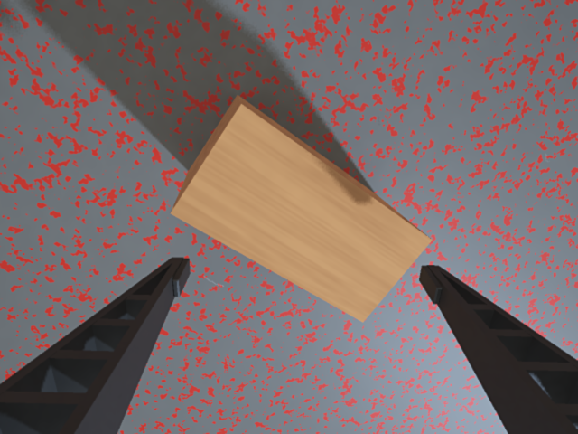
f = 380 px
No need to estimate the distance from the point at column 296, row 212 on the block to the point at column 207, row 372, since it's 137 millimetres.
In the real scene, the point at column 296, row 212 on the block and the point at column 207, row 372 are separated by 137 millimetres, point to point.
